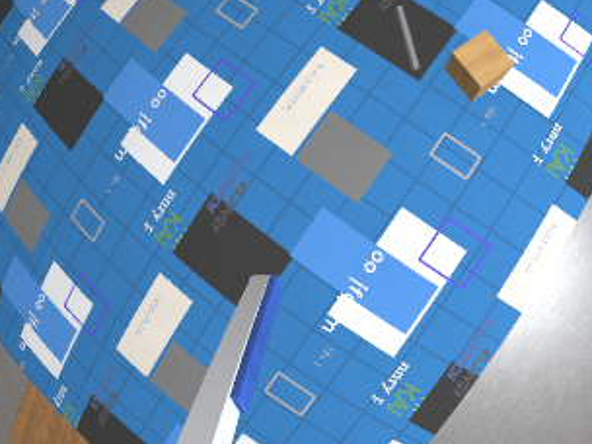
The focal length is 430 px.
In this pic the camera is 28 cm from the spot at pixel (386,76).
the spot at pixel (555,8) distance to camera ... 25.7 cm
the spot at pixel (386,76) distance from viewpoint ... 28 cm
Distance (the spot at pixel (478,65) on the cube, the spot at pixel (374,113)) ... 7.8 cm
